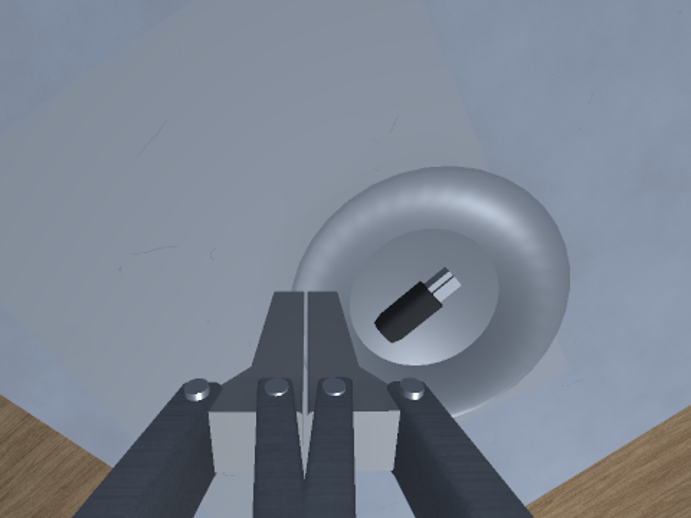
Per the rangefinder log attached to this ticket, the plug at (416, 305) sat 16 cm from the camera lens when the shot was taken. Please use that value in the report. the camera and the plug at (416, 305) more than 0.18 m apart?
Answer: No
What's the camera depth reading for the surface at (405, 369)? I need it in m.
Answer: 0.182 m
